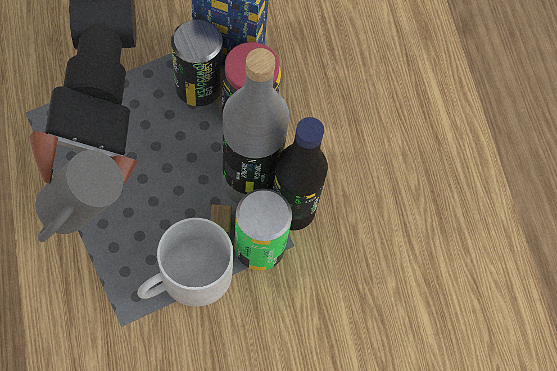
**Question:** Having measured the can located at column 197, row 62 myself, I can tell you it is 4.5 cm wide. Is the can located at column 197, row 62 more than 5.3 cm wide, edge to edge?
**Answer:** No.

